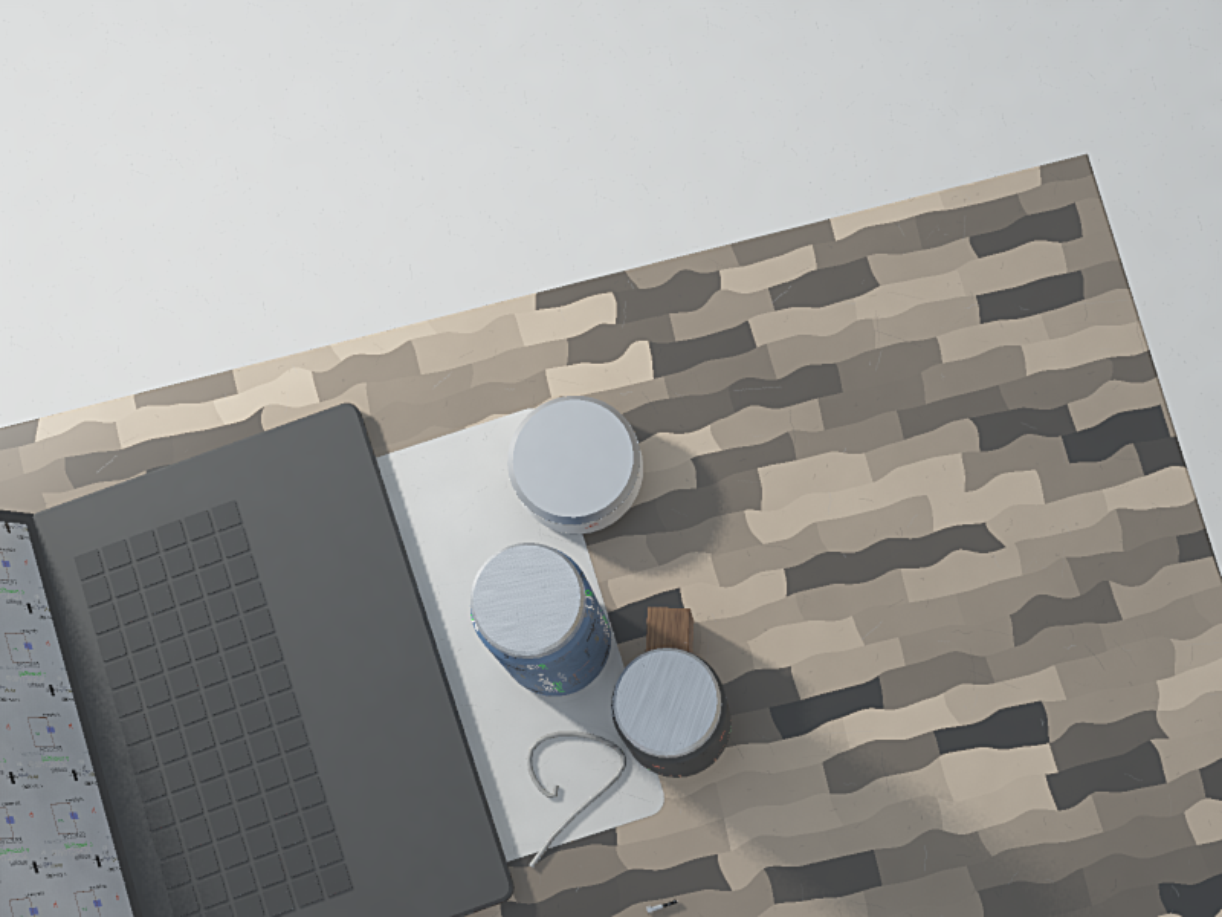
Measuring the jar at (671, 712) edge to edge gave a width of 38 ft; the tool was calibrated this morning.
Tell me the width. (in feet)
38 ft can't be right. It looks like about 0.2 ft.
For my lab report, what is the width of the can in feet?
Roughly 0.3 ft
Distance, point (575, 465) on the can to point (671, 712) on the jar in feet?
Roughly 0.6 ft
